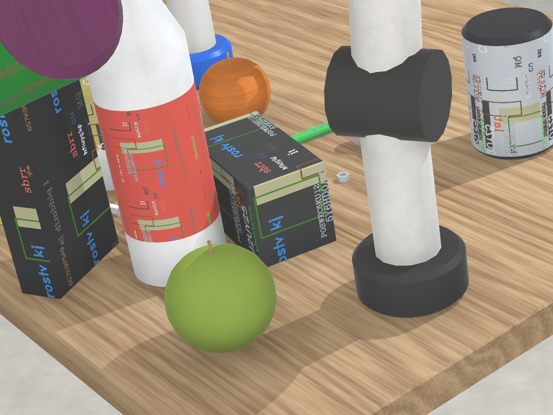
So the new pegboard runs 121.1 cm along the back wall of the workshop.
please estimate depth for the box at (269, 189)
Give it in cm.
100.7
